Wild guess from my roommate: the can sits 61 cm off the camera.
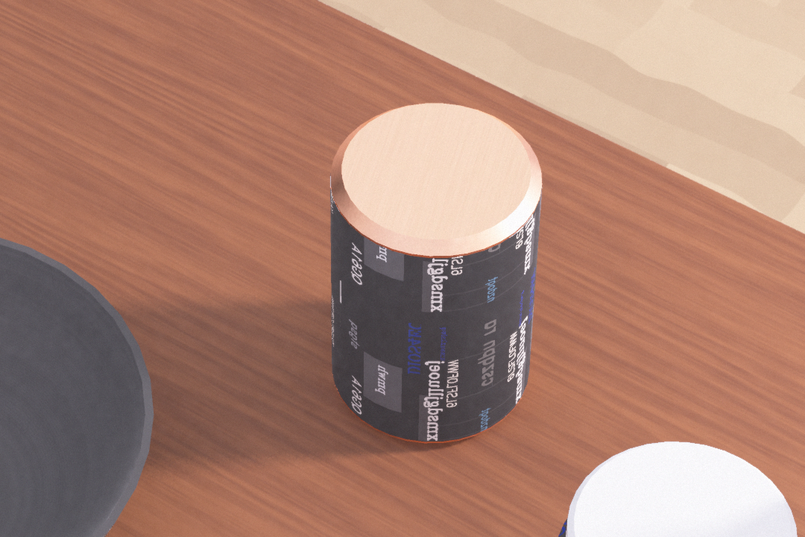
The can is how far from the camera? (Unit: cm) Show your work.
True size ≈ 7.2 cm
Edge pixels: (331, 273), (535, 273)
Size in pixels = 535 - 331 = 204 px
Focal length ≈ 2890 px
Distance = focal length × true size / size in pixels = 2890 × 7.2 / 204 = 102.0 cm
